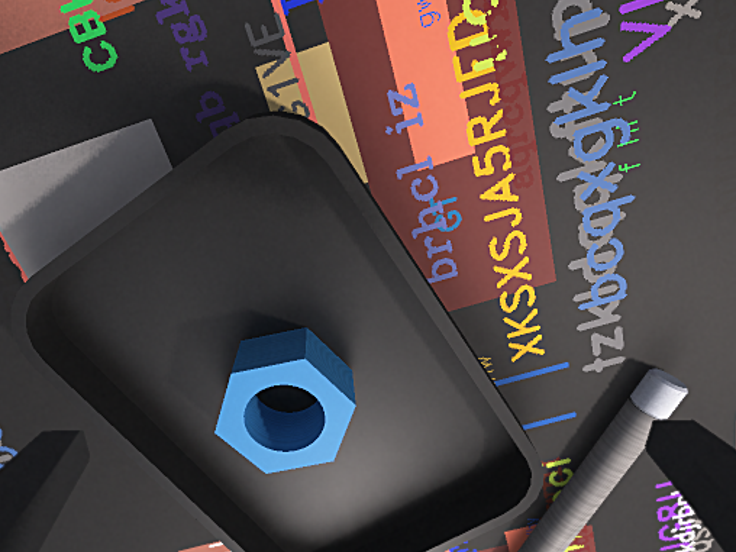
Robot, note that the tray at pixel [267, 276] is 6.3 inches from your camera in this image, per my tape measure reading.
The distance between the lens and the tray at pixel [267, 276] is 6.3 inches.
